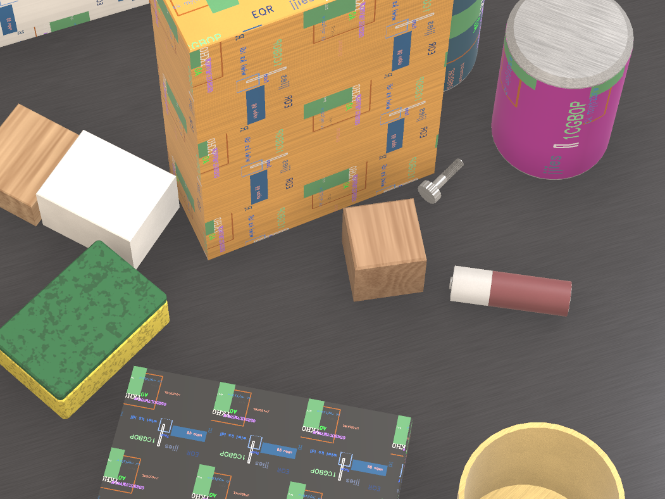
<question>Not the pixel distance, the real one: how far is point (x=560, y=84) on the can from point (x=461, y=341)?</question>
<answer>0.162m or so.</answer>
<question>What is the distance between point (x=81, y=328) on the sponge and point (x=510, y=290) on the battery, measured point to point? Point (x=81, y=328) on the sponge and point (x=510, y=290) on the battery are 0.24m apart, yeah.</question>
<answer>The answer is 0.24m.</answer>
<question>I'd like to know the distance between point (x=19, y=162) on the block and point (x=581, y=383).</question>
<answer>Straight line: 0.345m.</answer>
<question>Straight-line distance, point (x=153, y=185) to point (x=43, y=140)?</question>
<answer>It comes to 0.077m.</answer>
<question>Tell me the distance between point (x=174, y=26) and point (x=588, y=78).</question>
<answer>I get 0.244m.</answer>
